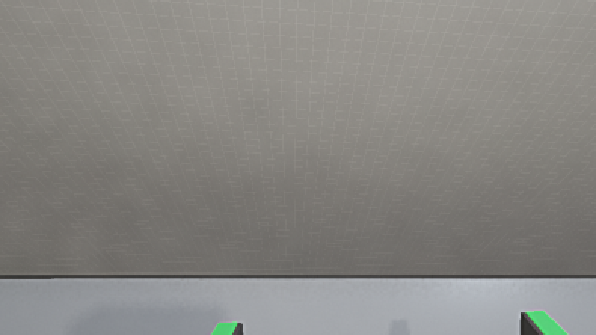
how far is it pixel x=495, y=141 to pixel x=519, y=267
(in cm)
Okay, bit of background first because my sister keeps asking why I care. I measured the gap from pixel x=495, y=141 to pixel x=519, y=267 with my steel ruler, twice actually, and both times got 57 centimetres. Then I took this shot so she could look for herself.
57
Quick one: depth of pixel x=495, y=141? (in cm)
59.5
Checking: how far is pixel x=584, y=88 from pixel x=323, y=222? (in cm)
46.5
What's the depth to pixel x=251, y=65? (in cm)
49.5
